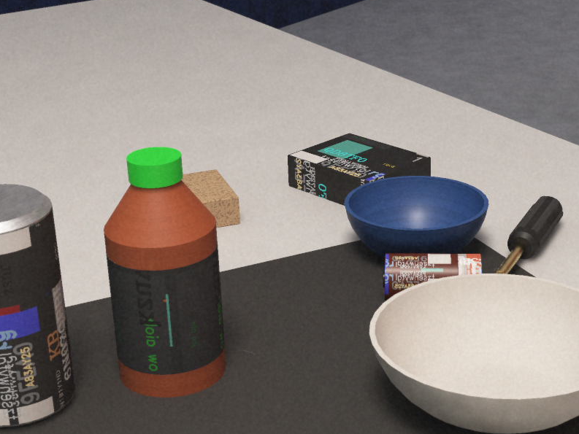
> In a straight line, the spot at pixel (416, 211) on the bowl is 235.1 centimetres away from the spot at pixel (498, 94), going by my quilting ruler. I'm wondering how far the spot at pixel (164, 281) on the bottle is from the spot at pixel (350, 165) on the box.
27.7 centimetres
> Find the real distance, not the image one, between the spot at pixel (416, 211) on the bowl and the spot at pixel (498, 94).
235.1 centimetres
